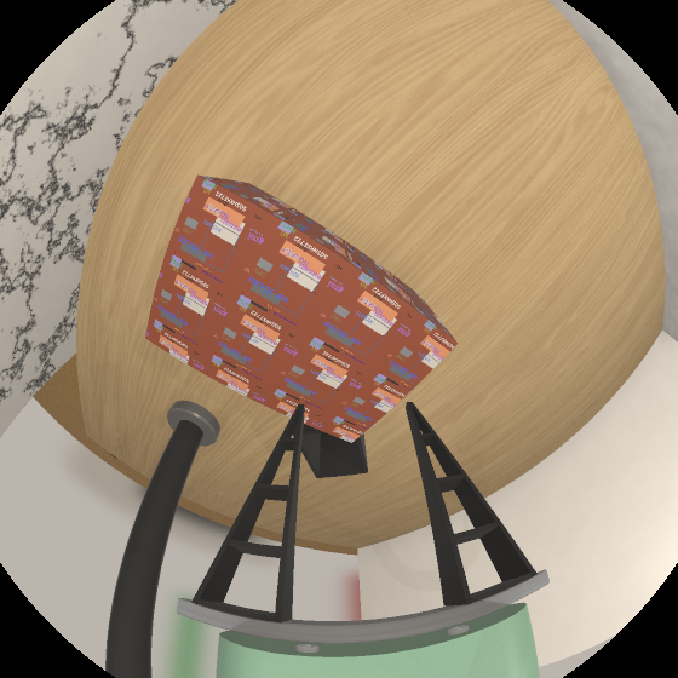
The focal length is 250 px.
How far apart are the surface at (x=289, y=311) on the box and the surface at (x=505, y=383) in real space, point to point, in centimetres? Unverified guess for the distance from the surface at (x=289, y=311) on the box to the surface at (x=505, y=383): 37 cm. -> ~33.8 cm
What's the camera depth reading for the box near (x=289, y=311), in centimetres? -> ~15.1 cm
